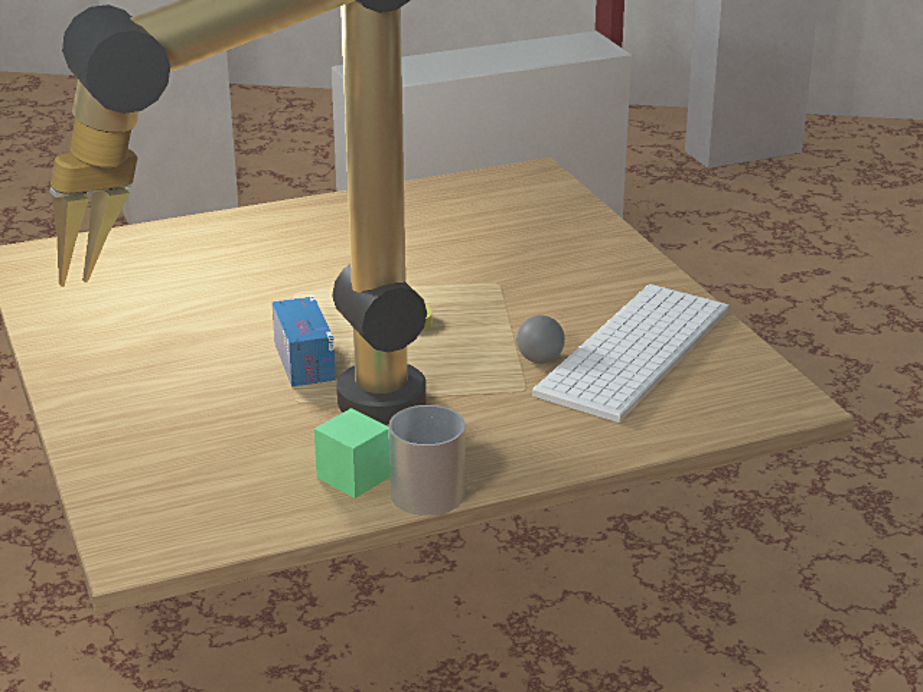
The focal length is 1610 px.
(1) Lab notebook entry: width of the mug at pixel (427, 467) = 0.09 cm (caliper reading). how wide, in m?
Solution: 0.09 cm can't be right. It looks like about 0.09 metres.
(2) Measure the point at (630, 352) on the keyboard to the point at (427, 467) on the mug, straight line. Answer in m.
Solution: ~0.46 metres
